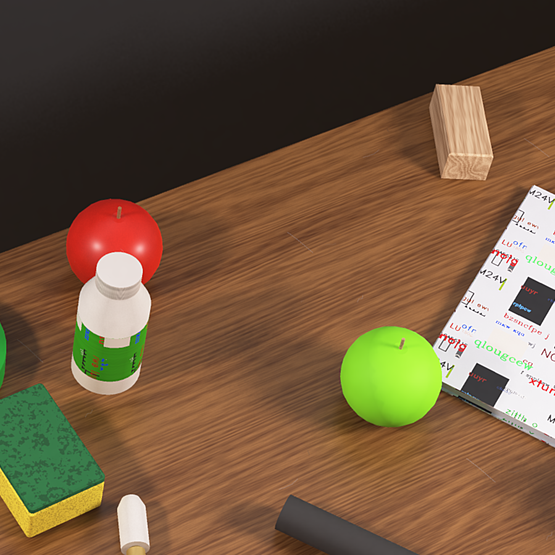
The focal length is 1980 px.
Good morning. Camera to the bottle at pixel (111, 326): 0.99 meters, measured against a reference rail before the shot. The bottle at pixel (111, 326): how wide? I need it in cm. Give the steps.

Distance from the camera ≈ 99.0 cm (given)
Edge pixels: (77, 318), (146, 328)
Size in the image = sqrt((146 - 77)^2 + (328 - 318)^2) = 70 px
Actual size = distance from the camera * size in the image / focal length = 99.0 * 70 / 1980 = 3.5 cm
